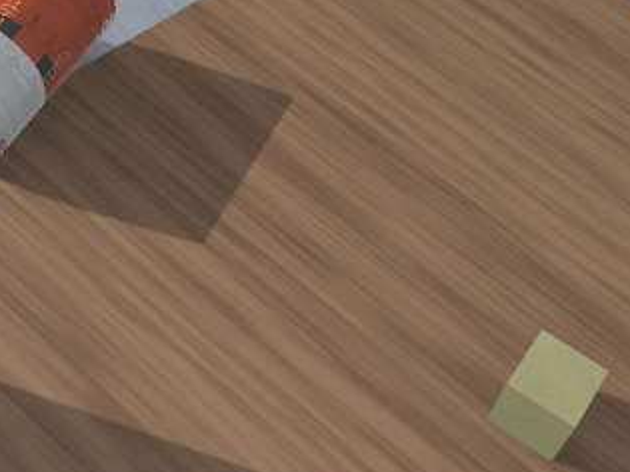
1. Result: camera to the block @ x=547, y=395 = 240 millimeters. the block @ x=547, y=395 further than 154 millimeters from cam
Yes
